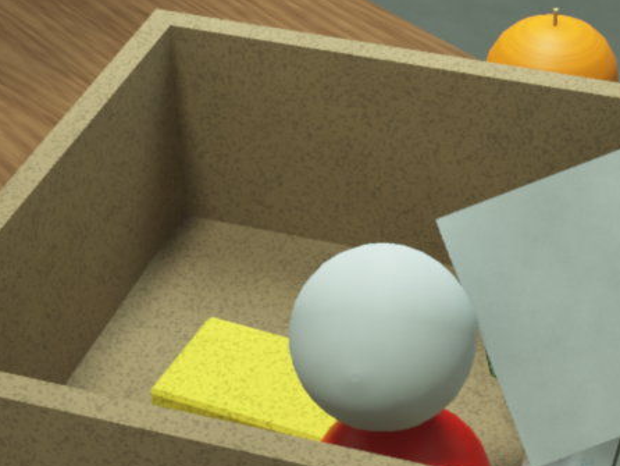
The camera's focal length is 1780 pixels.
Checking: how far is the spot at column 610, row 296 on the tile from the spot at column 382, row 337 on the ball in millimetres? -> 101 mm
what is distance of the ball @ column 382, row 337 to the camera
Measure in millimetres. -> 665 mm
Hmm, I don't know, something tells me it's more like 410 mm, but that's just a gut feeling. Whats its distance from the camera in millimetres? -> 665 mm
